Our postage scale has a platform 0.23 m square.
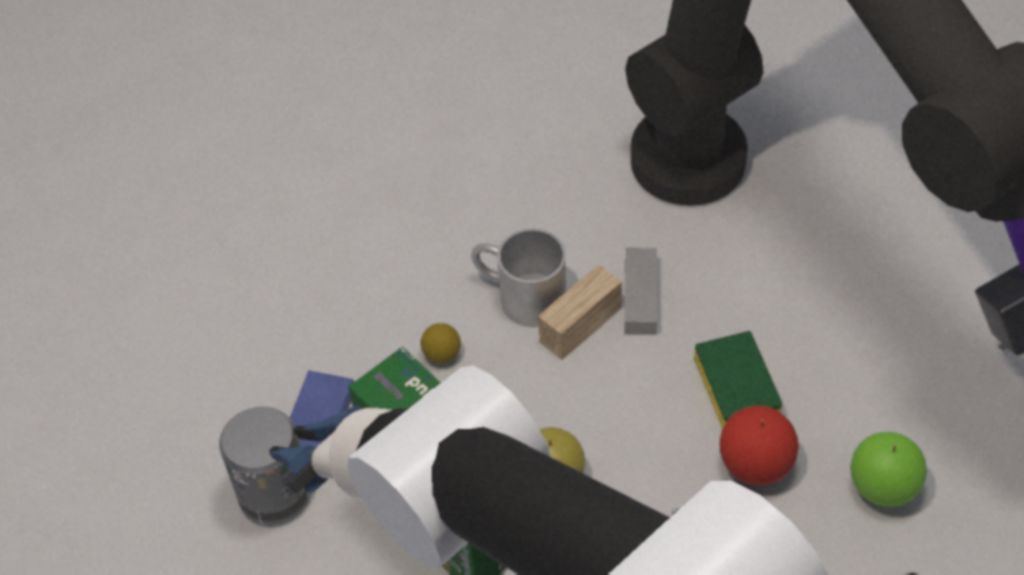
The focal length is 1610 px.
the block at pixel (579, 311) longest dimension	0.11 m
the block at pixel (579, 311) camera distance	1.68 m
